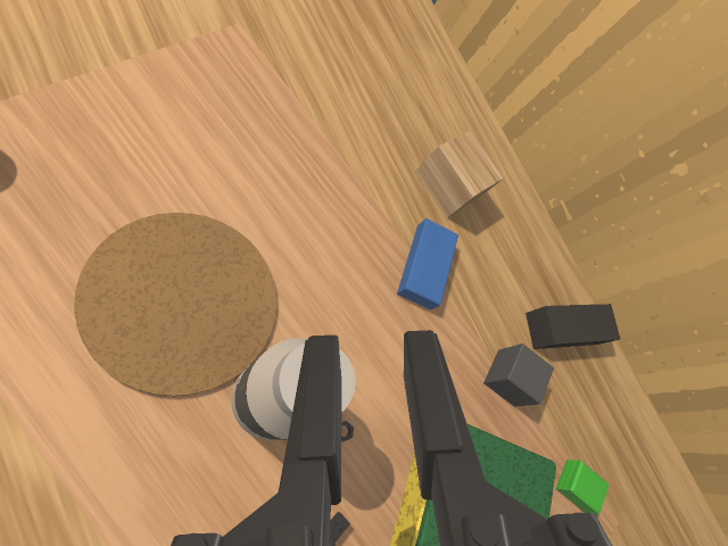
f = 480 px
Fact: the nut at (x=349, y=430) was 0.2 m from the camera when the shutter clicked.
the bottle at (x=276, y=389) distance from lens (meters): 0.134
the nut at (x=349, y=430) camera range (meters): 0.2
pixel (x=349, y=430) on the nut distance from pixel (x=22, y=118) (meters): 0.184
